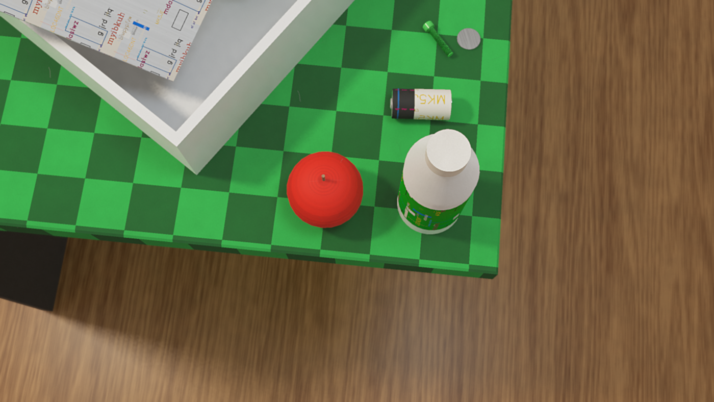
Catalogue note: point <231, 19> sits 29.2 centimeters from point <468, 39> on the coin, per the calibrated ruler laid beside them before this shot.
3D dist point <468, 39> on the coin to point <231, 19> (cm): 29.2
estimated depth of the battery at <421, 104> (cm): 86.5
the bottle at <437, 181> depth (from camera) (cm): 71.2
